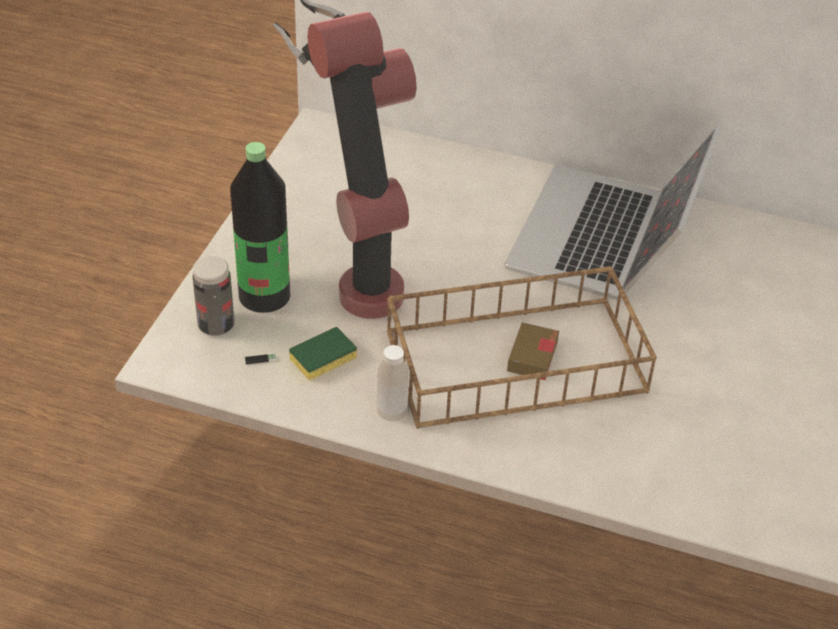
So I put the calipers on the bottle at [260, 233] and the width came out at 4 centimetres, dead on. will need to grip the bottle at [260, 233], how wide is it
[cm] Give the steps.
Actual span: about 4.0 cm (from the question)
There's nothing to calculate: the width is 4.0 cm.
